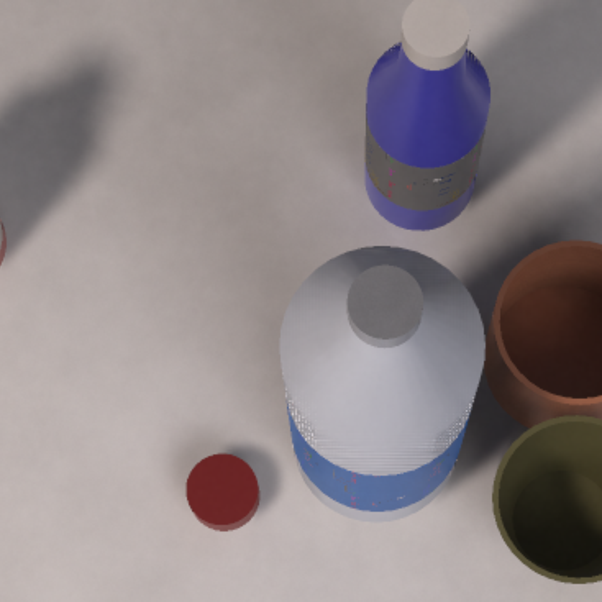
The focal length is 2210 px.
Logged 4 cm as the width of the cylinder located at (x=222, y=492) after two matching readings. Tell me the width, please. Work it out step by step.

Physical span = 4.0 cm (from the question)
No estimate is needed, so the answer is 4.0 cm.
